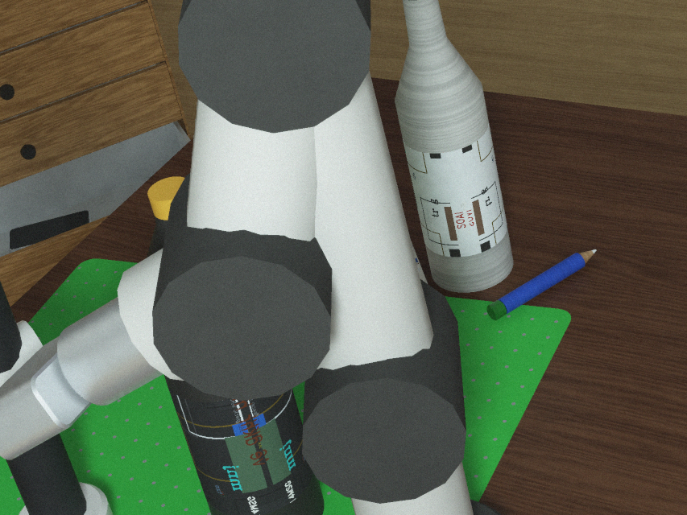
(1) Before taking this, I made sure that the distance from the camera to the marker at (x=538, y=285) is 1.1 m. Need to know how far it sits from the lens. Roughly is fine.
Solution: 1.1 m
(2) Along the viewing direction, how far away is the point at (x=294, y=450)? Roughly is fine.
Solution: approximately 0.94 m
